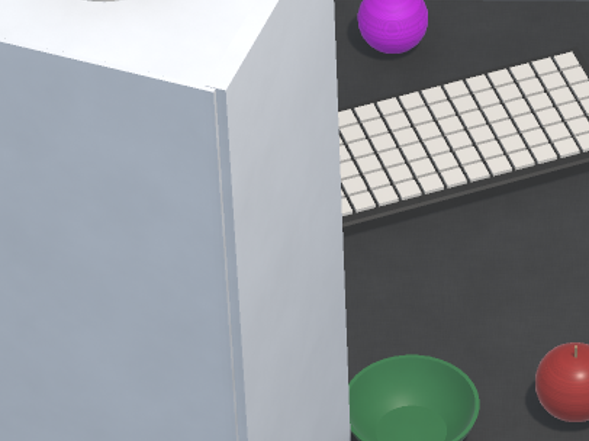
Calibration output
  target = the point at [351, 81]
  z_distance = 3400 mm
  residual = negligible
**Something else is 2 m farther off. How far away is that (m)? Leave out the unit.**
5.4

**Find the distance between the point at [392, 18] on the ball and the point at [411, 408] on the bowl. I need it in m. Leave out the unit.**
0.4

